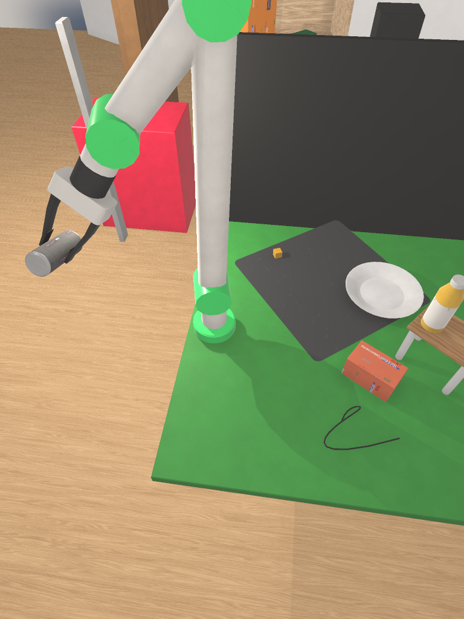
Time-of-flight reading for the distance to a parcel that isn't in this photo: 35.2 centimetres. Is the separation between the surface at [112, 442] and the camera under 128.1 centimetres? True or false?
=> false
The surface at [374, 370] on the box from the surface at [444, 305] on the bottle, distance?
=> ~20.8 centimetres
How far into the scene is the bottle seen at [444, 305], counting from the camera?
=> ~85 centimetres
